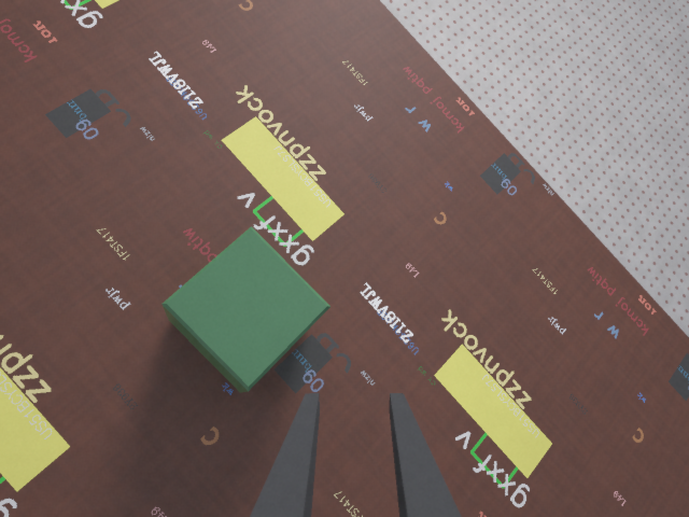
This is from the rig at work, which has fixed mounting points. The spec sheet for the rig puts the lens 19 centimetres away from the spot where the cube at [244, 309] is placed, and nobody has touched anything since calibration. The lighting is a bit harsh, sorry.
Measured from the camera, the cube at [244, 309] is 19 centimetres away.
